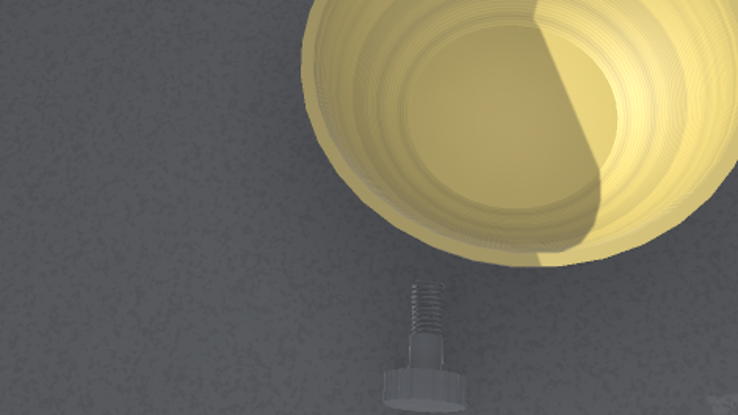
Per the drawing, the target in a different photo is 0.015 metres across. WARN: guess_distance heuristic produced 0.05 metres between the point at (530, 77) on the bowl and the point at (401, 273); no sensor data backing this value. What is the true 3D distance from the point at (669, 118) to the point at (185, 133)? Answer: 0.13 metres
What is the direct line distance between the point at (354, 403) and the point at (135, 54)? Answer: 0.12 metres
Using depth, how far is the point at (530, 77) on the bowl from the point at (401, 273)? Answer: 0.06 metres
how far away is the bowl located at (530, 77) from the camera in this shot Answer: 0.24 metres
